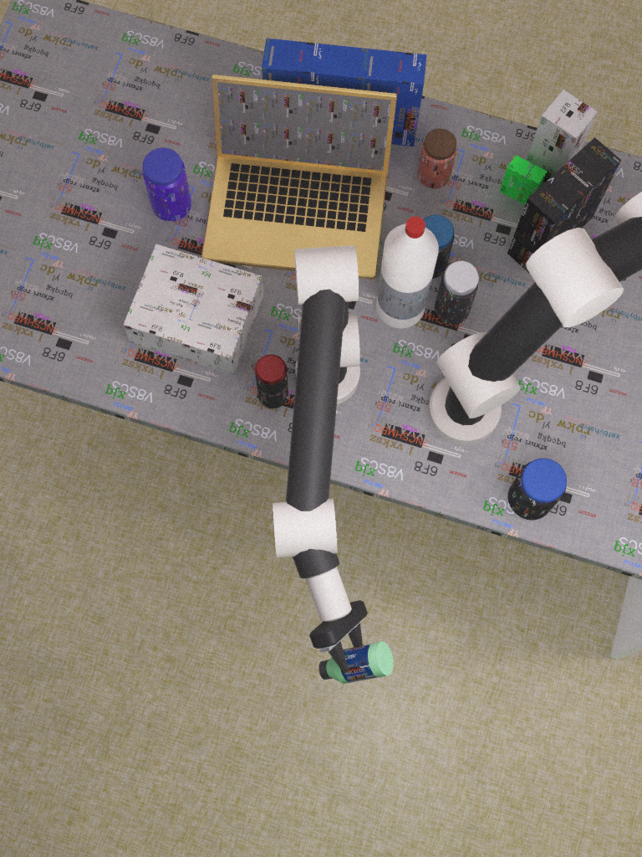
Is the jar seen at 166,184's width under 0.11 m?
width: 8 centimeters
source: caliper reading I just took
Yes.
